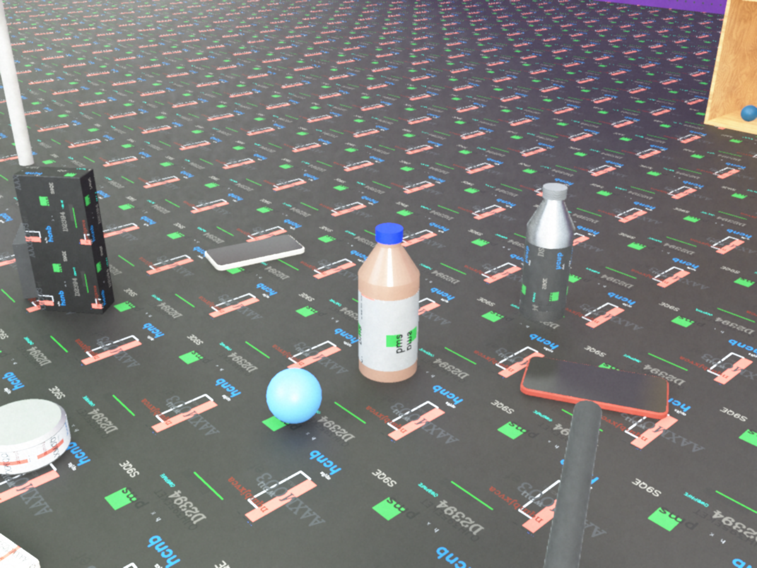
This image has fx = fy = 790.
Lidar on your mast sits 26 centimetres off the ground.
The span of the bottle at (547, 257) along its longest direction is 18 centimetres.
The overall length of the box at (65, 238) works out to 19 centimetres.
